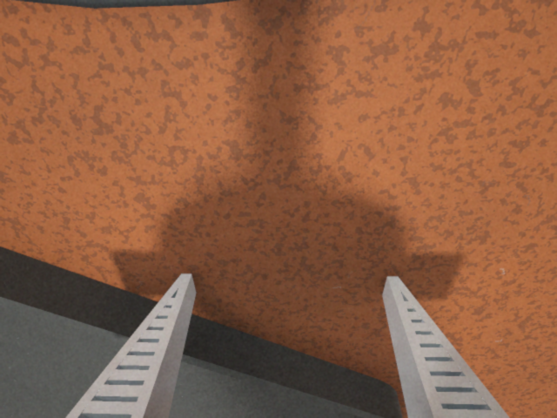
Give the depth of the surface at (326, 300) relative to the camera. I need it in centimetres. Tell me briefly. The surface at (326, 300) sits about 13.6 cm away.
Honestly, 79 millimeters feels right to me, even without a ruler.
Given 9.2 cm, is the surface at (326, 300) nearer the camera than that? No.
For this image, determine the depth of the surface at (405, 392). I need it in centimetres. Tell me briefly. 10.5 cm.
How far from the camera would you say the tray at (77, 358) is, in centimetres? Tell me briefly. I'd estimate 16 cm.
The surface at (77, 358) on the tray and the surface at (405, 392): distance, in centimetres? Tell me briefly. That's roughly 14 cm.
